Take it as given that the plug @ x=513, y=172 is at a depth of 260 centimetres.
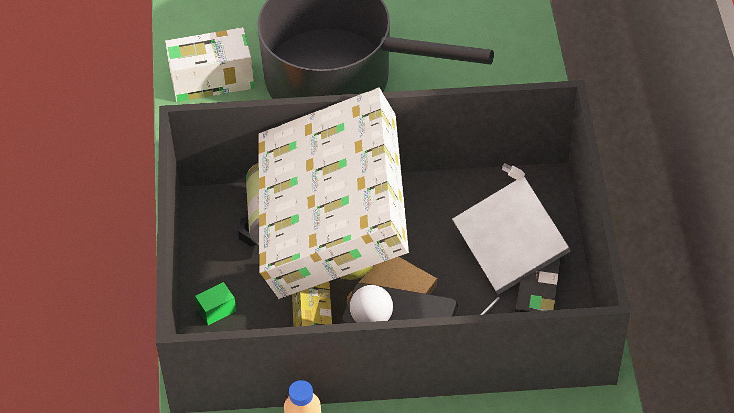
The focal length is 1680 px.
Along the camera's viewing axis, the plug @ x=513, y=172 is 260 centimetres out.
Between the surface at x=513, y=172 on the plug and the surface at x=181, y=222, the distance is 54 centimetres.
